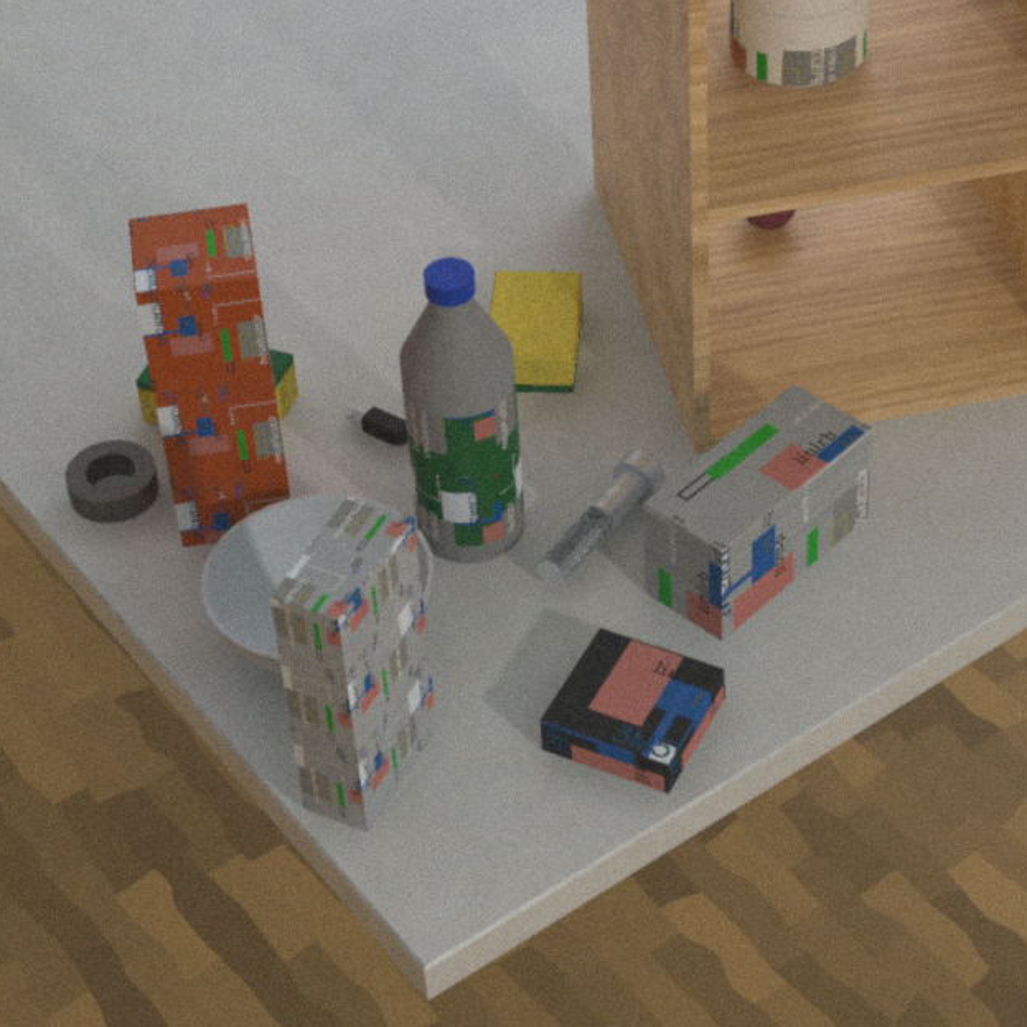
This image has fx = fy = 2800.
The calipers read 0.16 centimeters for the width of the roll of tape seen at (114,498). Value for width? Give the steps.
0.16 centimeters can't be right, so I'll go by the picture.
Depth: about 177.5 cm
Edges: (67, 490), (155, 473)
Apparent size = sqrt((155 - 67)^2 + (490 - 473)^2) = 90 px
True size = depth * apparent size / focal length = 177.5 * 90 / 2800 = 5.7 cm
